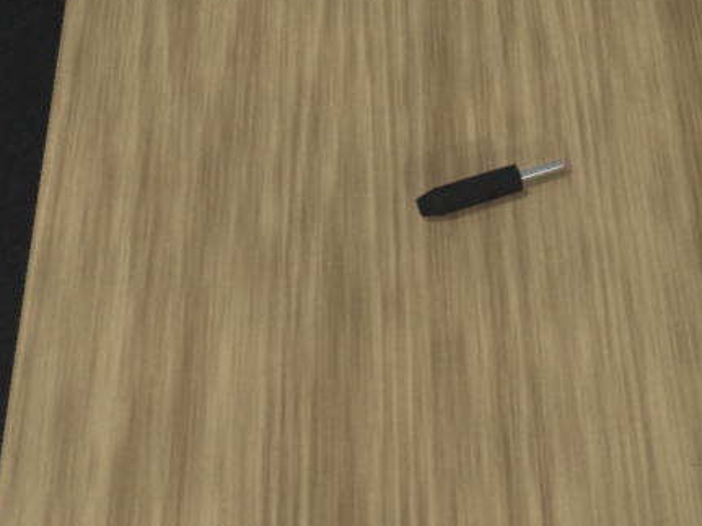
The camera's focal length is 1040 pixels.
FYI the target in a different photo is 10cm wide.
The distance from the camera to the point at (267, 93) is 41cm.
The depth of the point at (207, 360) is 36cm.
